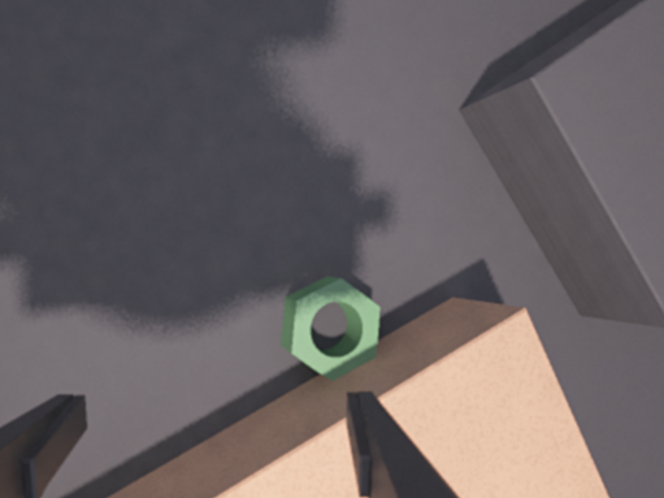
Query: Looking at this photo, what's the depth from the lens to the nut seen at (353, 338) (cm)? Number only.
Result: 21.8
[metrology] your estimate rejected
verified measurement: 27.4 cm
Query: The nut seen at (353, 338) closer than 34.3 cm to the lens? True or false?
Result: True.
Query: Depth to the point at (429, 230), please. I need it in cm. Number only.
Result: 30.2
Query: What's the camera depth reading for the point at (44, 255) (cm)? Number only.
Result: 24.2
